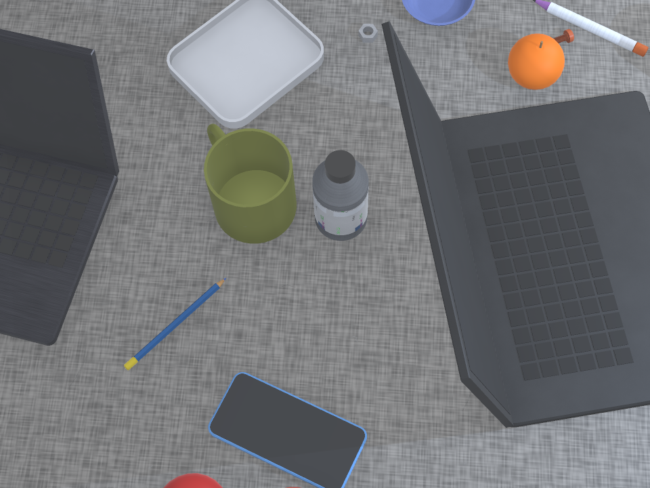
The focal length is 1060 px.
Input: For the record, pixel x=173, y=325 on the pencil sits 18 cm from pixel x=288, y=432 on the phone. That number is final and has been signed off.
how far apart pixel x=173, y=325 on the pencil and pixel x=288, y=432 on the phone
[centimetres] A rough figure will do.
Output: 18
